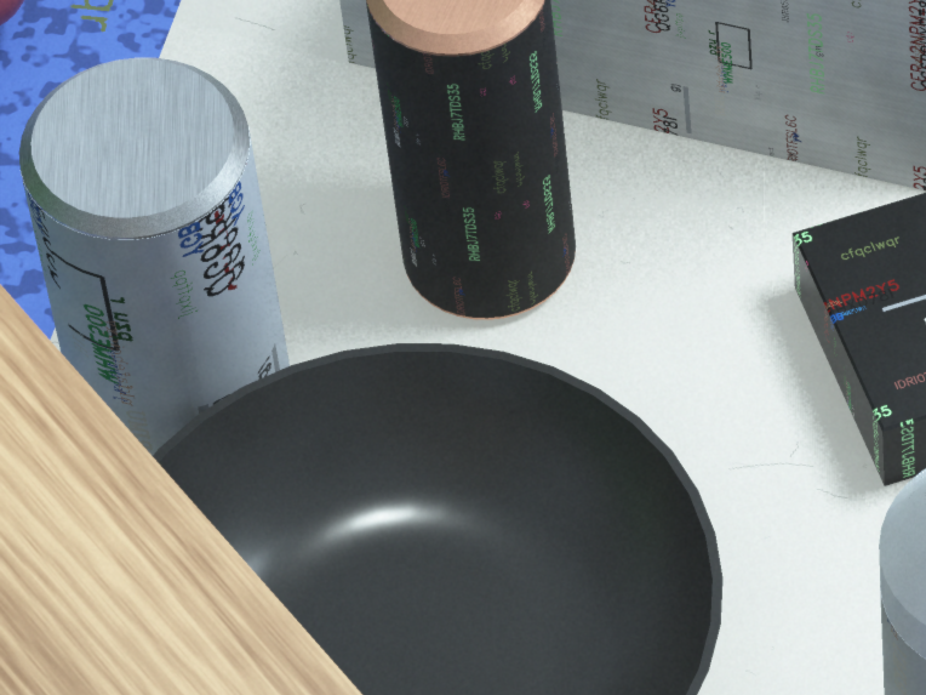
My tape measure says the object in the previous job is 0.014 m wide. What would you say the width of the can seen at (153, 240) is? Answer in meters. I'd say 0.07 m.
